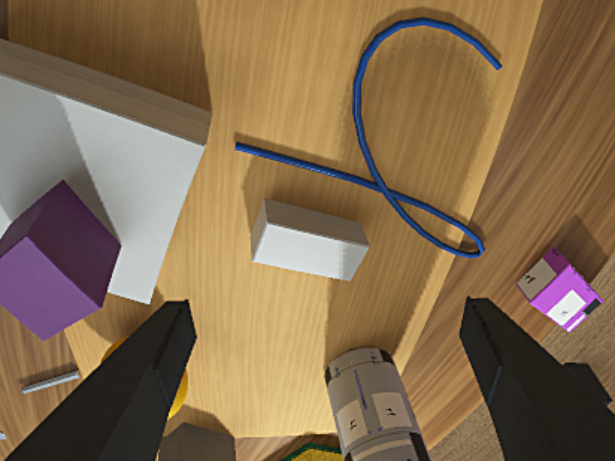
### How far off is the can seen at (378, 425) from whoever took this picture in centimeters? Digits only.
22.8

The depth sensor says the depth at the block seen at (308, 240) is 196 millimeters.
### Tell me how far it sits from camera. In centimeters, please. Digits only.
19.6

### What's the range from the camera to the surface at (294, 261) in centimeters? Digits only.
20.2

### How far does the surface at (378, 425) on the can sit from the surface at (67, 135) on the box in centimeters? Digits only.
22.2

